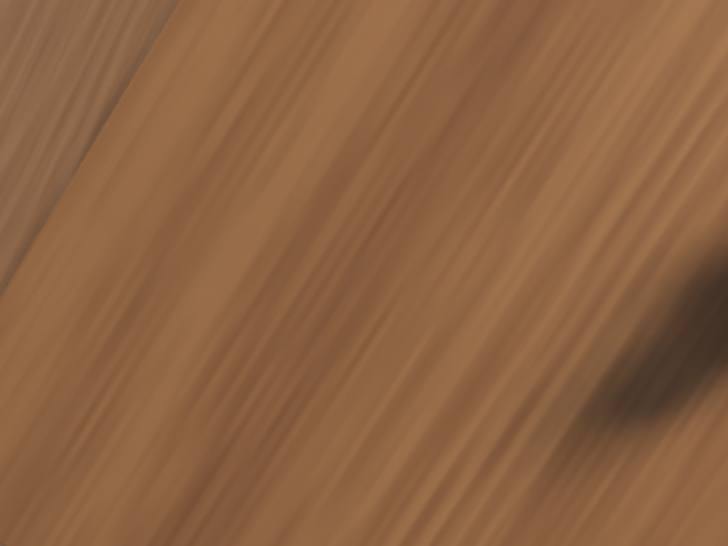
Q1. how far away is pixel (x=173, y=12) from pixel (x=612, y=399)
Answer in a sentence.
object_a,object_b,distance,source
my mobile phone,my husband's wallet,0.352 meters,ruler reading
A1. From pixel (x=612, y=399) to pixel (x=173, y=12) it is 0.119 meters.

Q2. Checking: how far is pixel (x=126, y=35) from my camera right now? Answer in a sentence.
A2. Relative to the camera, pixel (x=126, y=35) sits at a depth of 0.214 meters.

